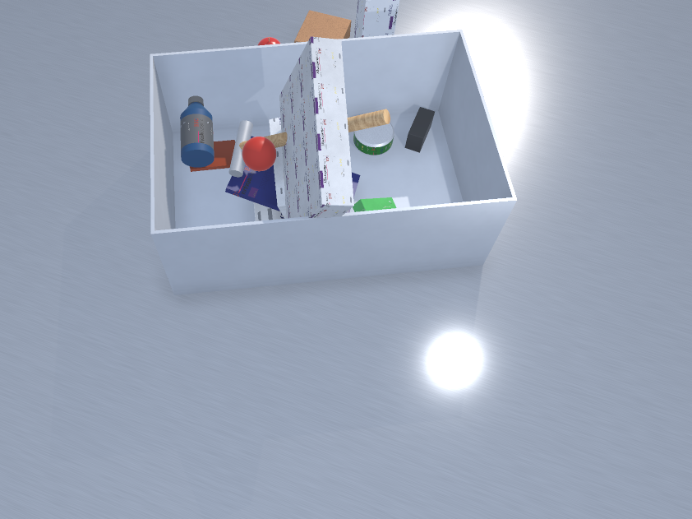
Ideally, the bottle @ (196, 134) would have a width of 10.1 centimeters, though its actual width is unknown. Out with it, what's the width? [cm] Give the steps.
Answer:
Depth ≈ 120.8 cm
Opposite edges: (181, 132), (212, 131)
Apparent span = √((212 − 181)² + (132 − 131)²) = 31 px
Focal length ≈ 640 px
Physical span = depth × apparent span ÷ focal length = 120.8 × 31 ÷ 640 = 5.9 cm
